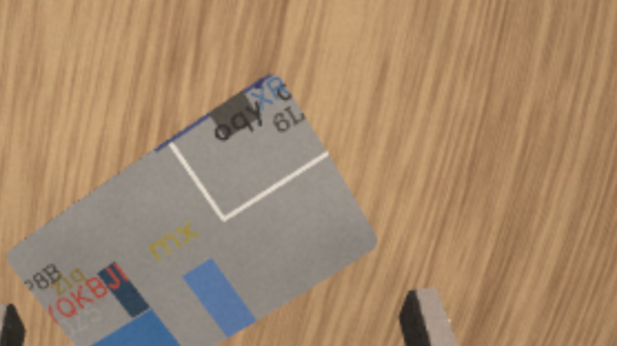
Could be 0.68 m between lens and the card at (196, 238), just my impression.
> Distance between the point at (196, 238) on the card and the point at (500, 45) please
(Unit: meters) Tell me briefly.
Around 0.095 m.
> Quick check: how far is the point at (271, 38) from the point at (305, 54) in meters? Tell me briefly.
Just about 0.009 m.
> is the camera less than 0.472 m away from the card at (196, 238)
yes
